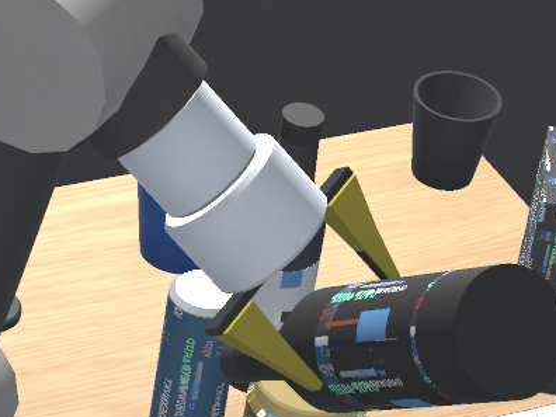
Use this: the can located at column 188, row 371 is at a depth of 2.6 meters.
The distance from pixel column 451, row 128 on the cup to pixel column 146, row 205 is 0.3 meters.
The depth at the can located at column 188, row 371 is 2.6 meters.
